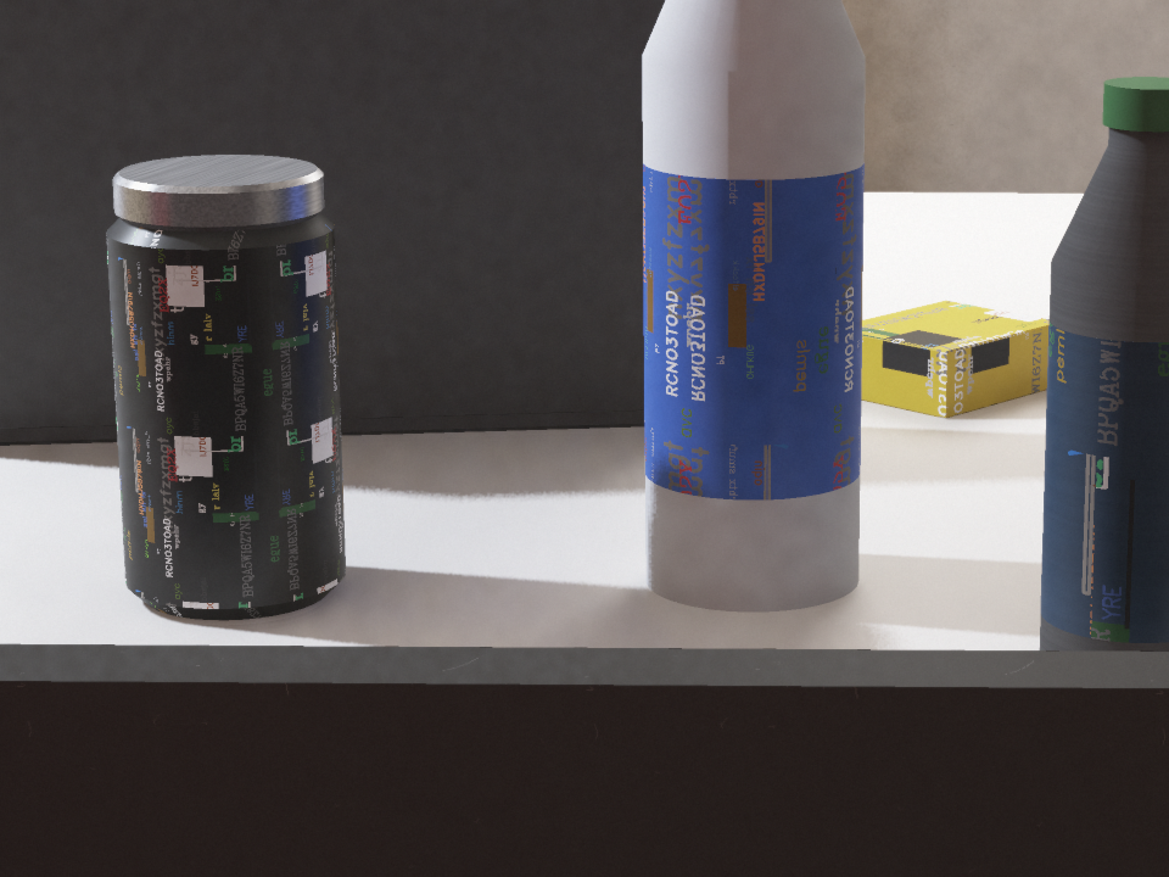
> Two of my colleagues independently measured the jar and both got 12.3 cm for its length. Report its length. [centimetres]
12.3 cm
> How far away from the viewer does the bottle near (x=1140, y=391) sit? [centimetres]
69.5 cm
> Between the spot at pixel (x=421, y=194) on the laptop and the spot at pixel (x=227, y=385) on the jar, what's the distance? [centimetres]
18.6 cm
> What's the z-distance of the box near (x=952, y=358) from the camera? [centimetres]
97 cm
